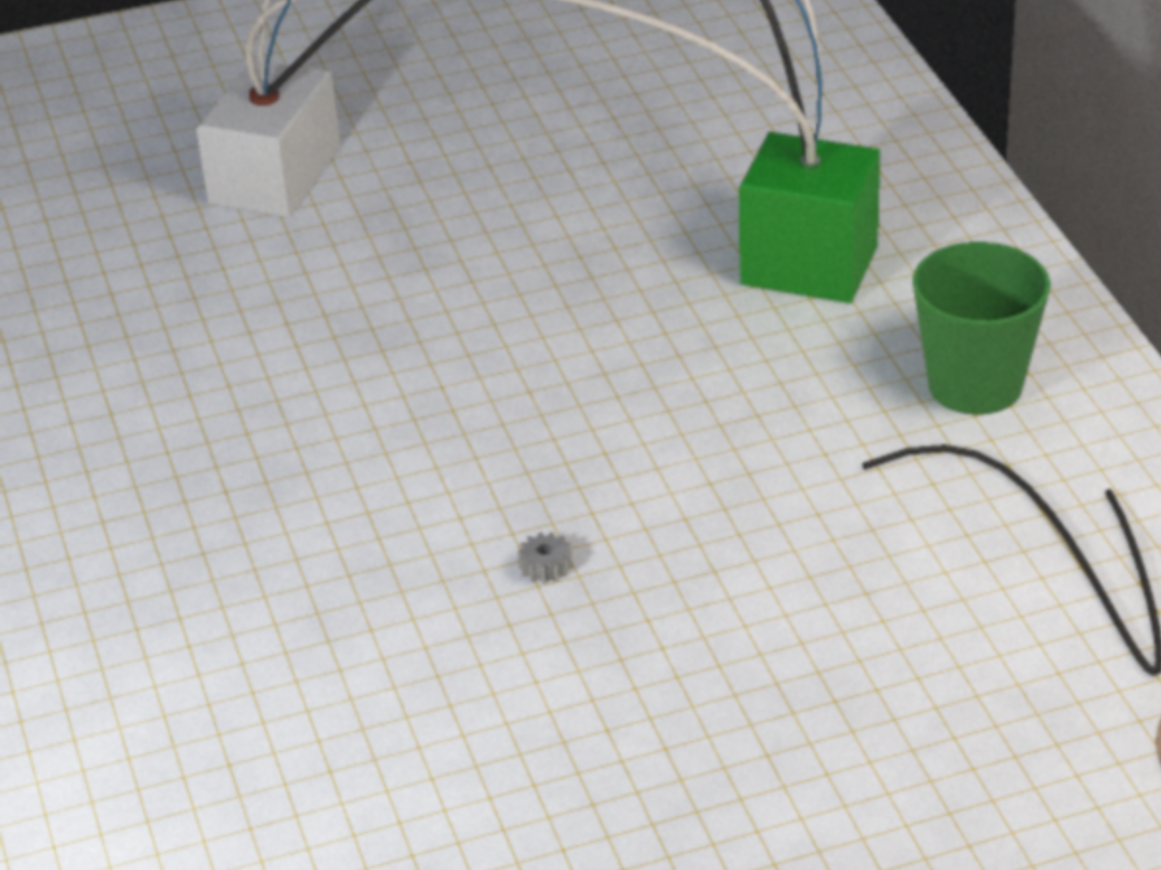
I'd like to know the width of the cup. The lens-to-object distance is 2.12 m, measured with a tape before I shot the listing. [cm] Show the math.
Distance from the camera ≈ 212.0 cm (as stated)
Endpoints: (920, 327), (1038, 327)
Size in the image = 1038 - 920 = 118 px
Focal length ≈ 2850 px
Real size = distance from the camera · size in the image / focal length = 212.0 · 118 / 2850 = 8.8 cm
